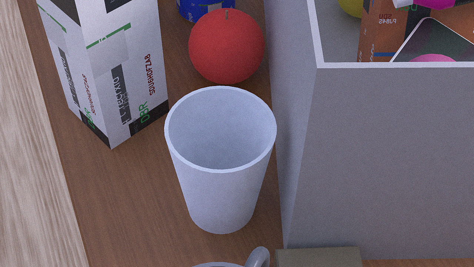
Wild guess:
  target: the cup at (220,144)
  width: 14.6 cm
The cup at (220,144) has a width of 7.6 cm.
